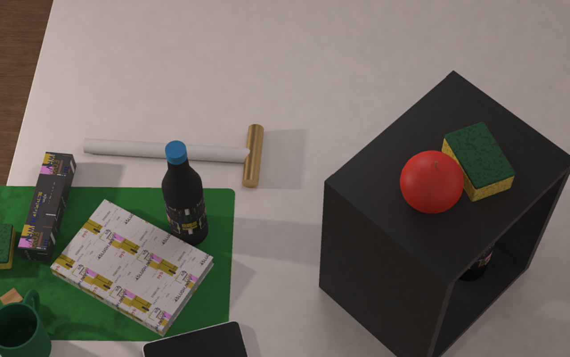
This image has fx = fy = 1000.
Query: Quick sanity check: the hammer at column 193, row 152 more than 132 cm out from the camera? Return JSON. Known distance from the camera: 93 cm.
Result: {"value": false}
